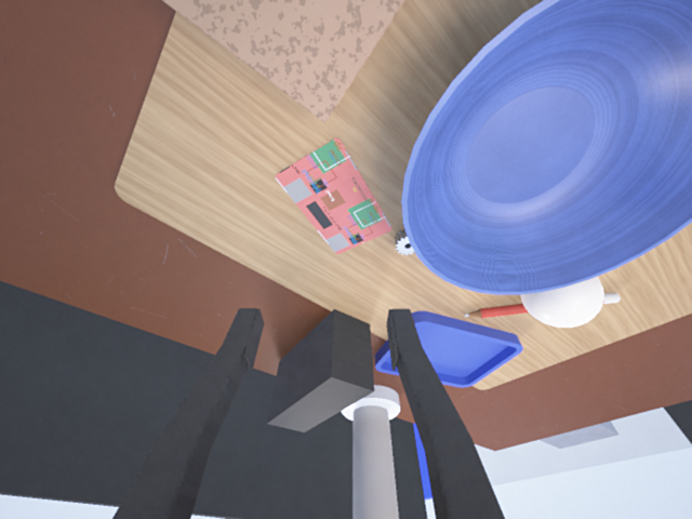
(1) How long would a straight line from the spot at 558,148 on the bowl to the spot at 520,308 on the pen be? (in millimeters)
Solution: About 164 millimetres.
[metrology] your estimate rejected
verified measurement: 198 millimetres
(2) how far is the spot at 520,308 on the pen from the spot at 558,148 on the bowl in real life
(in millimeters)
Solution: 198 millimetres.
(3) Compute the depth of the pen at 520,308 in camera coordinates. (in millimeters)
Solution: About 353 millimetres.
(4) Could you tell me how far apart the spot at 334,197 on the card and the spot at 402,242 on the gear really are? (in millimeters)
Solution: About 79 millimetres.
